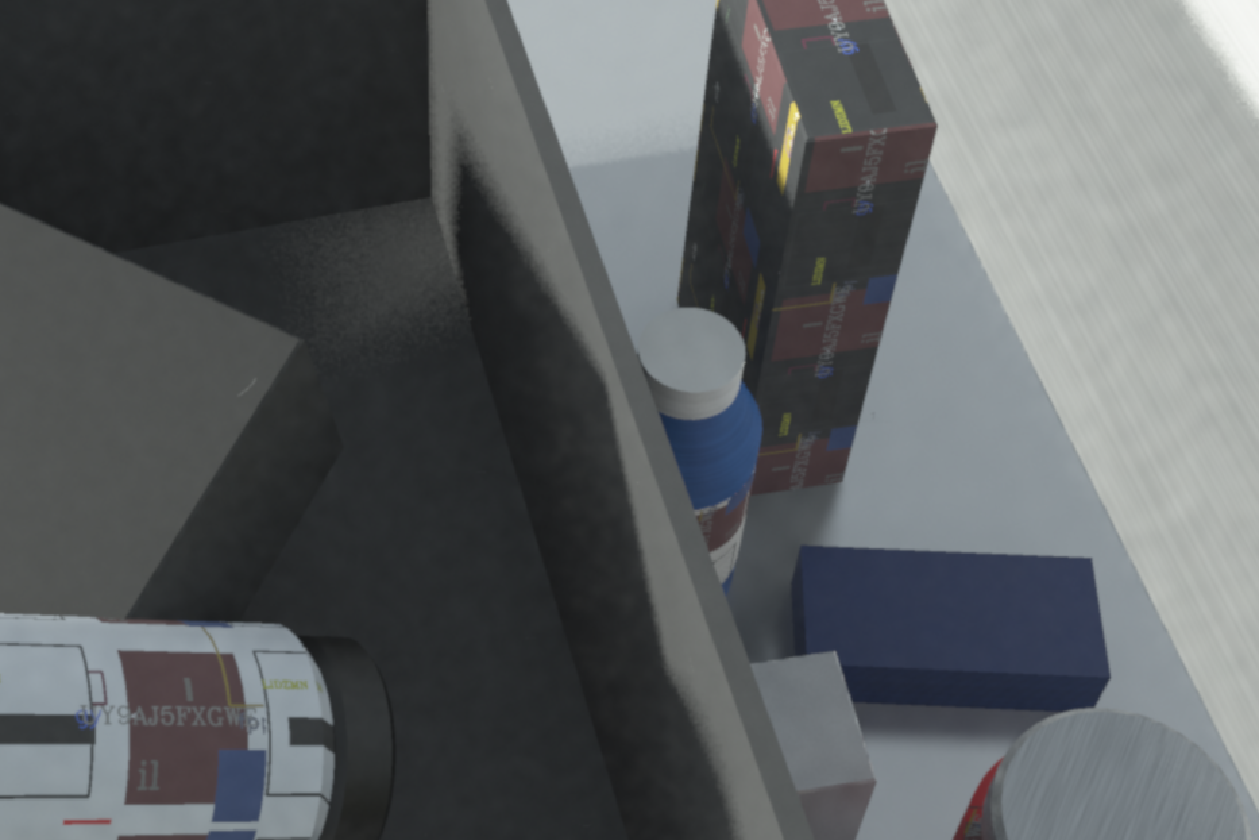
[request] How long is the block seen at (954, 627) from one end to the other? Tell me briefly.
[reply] It's about 9.5 centimeters long.
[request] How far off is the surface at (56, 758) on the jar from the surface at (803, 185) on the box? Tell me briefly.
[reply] Just about 25.7 centimeters.
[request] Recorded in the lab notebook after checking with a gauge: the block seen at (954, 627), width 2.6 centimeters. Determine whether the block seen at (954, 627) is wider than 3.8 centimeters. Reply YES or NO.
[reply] NO
